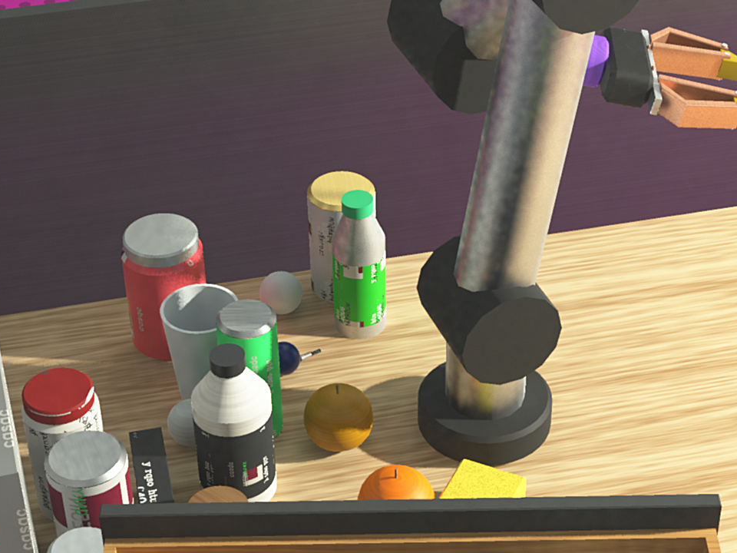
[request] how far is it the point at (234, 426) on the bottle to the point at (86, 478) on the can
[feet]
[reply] 0.5 ft
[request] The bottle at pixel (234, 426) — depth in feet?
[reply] 4.7 ft
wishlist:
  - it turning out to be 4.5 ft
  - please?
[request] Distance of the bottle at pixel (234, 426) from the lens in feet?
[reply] 4.7 ft
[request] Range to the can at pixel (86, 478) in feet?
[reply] 4.4 ft
